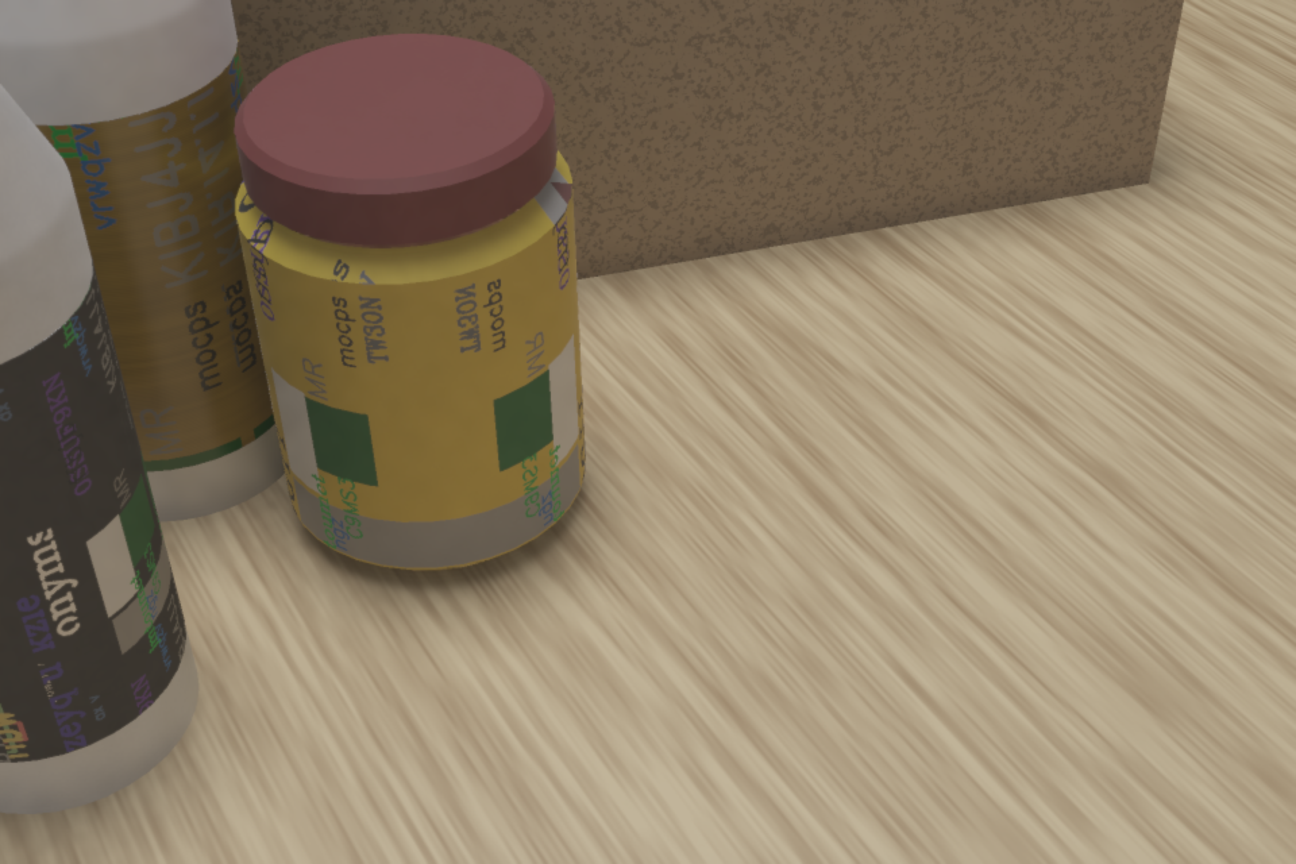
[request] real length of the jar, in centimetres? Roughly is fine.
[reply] 11 cm
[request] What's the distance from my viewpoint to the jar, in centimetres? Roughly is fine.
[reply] 33 cm
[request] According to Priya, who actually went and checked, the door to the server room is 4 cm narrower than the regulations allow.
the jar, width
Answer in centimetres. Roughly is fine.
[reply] 7 cm
